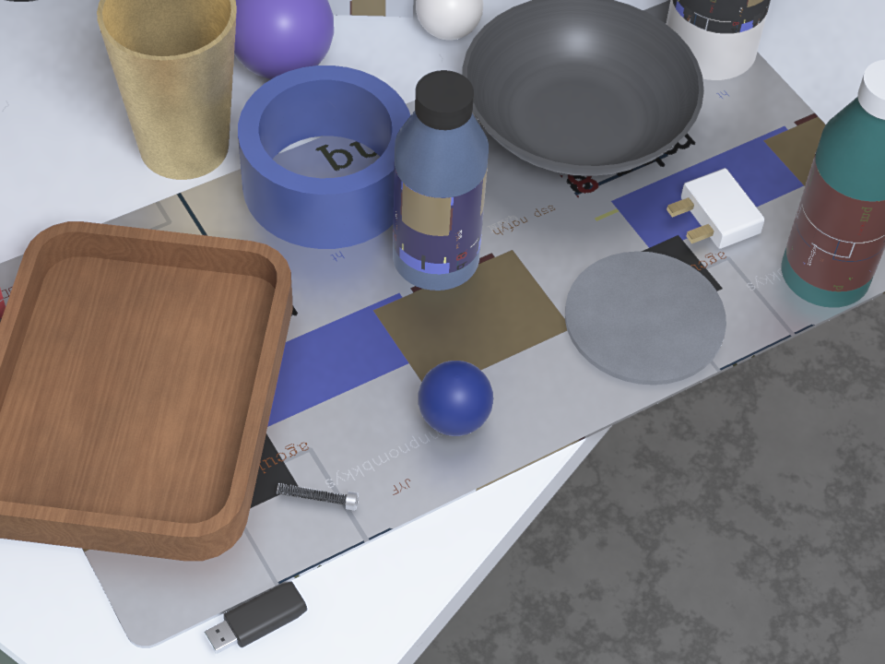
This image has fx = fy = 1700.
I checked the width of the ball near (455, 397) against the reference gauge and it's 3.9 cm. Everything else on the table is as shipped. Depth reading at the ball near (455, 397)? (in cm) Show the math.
True size ≈ 3.9 cm (your figure)
Edges: (418, 398), (492, 398)
Apparent size = 492 - 418 = 74 px
Distance from the camera = focal length · true size / apparent size = 1700 · 3.9 / 74 = 89.6 cm
